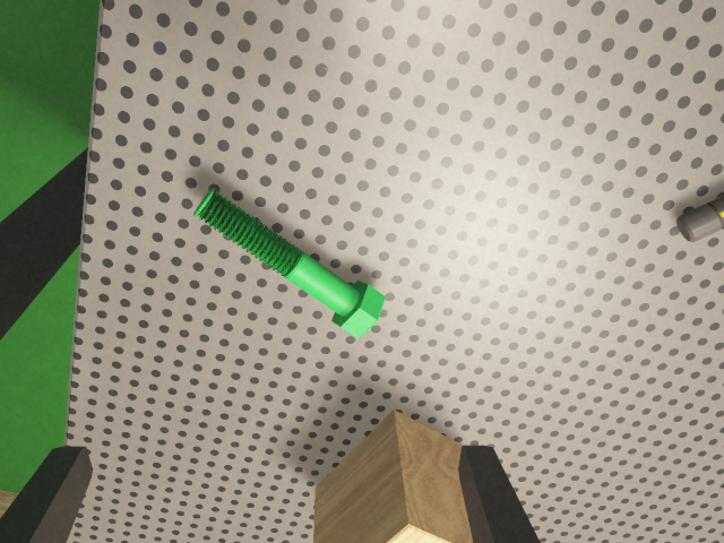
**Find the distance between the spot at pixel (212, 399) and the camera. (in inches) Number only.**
9.7

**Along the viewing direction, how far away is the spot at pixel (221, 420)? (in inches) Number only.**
9.9

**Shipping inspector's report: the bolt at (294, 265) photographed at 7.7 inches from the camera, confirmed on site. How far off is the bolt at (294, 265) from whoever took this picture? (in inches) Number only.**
7.7

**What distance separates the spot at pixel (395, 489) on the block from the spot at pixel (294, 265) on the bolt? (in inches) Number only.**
3.8

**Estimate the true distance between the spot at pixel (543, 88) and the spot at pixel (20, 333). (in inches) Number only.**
55.7

